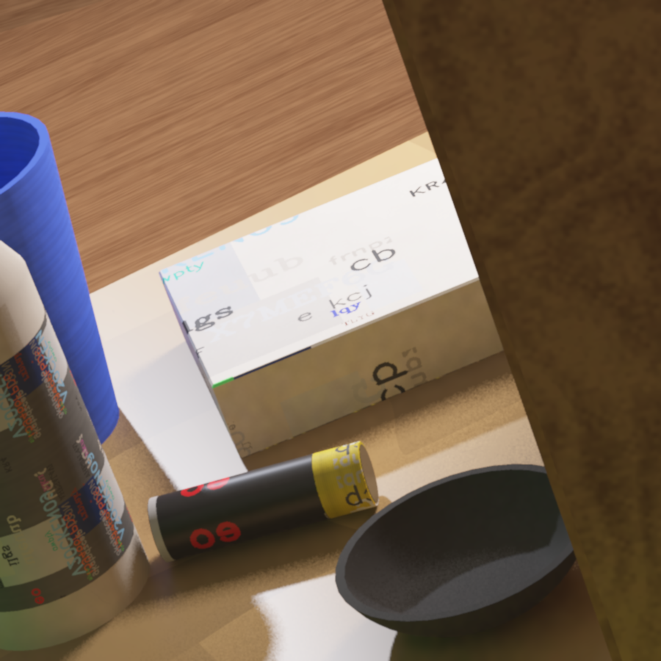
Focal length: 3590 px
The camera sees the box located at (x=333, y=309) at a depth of 118.7 cm.
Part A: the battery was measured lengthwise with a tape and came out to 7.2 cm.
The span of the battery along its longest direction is 7.2 cm.
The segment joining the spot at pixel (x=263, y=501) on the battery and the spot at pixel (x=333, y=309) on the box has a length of 9.3 cm.
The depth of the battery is 111.7 cm.
